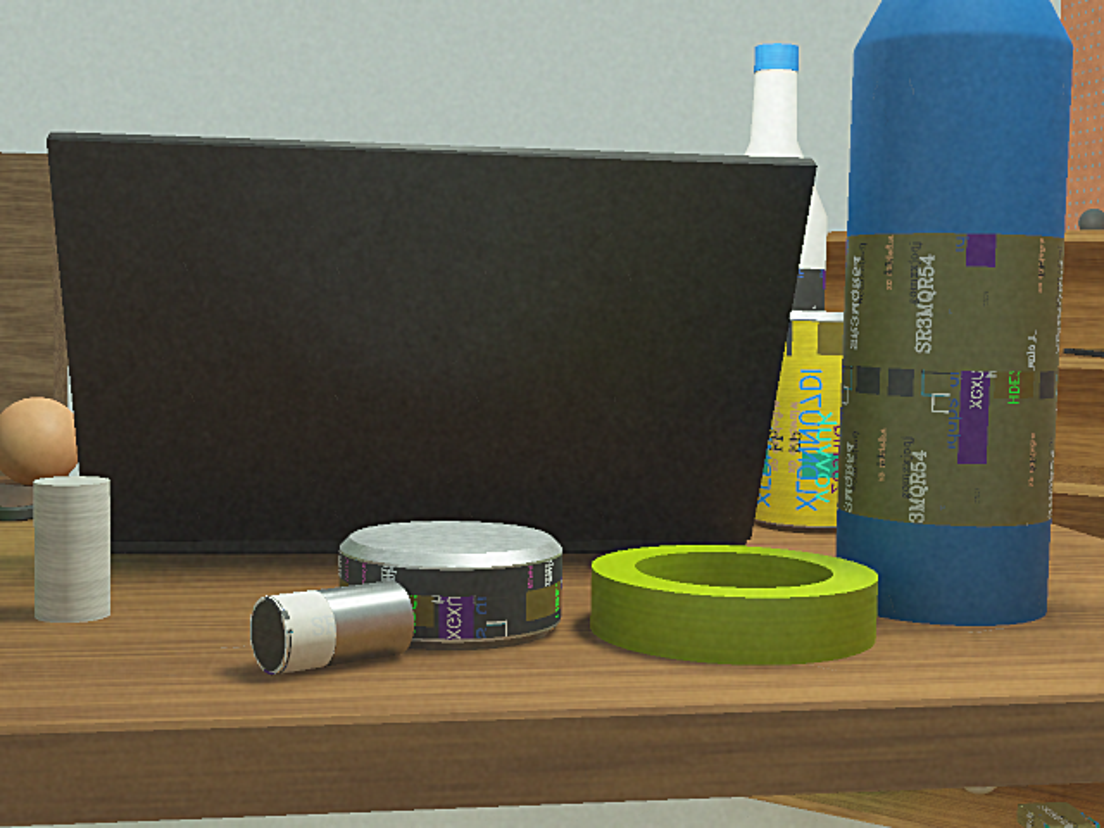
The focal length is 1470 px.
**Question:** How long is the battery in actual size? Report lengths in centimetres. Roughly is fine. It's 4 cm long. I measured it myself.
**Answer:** 4 cm

